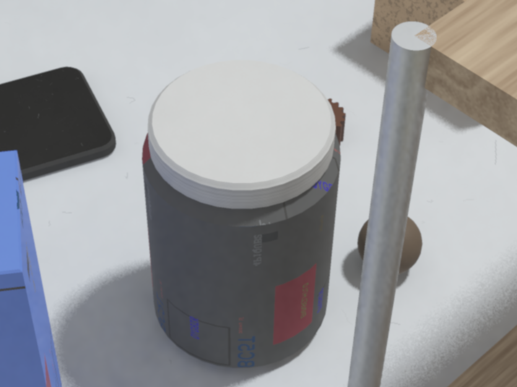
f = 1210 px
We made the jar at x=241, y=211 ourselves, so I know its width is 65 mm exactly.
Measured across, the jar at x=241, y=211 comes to 65 mm.
